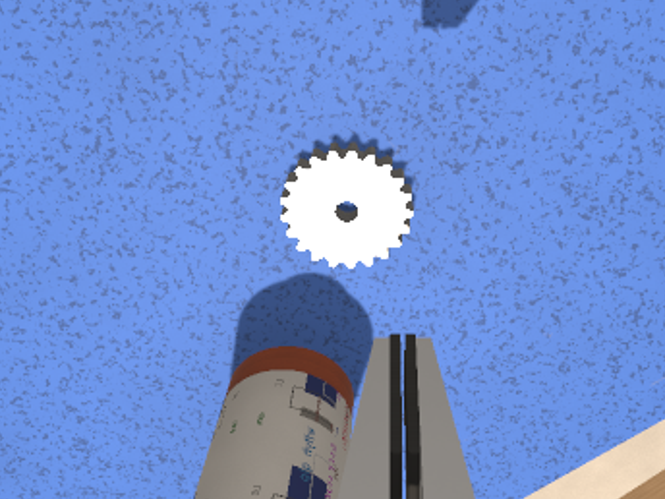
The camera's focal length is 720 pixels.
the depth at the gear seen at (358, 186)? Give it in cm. Approximately 26 cm.
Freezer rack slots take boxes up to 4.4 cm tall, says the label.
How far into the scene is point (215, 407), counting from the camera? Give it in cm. Point (215, 407) sits about 33 cm away.
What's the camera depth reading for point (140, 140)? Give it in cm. Looks like 26.7 cm.
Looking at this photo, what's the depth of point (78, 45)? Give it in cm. 25 cm, roughly.
